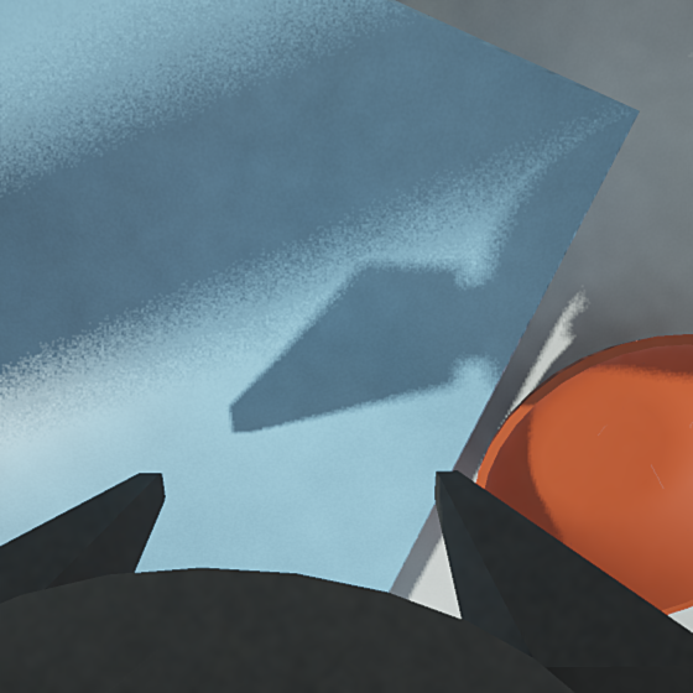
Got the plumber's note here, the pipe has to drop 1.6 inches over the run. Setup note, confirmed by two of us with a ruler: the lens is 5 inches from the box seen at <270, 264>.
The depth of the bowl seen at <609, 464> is 8 inches.
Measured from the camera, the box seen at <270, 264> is 5 inches away.
